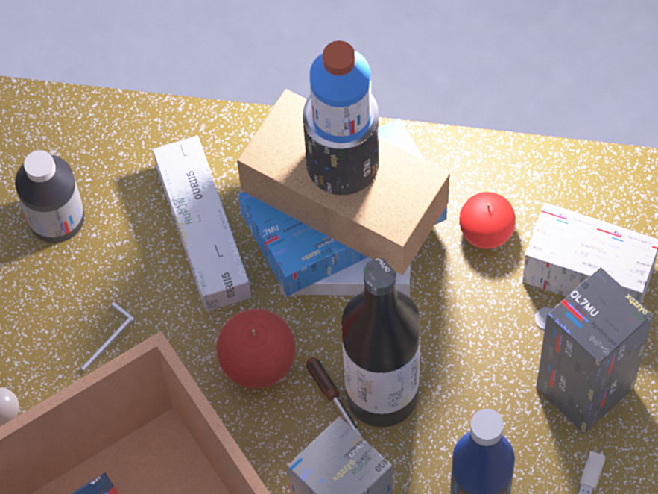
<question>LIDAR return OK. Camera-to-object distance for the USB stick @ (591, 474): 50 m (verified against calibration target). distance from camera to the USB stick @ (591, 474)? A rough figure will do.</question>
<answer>It looks closer to 2.2 m, so I'd double-check that 50 m.</answer>
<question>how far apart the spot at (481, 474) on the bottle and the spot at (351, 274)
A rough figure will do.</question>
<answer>0.3 m</answer>
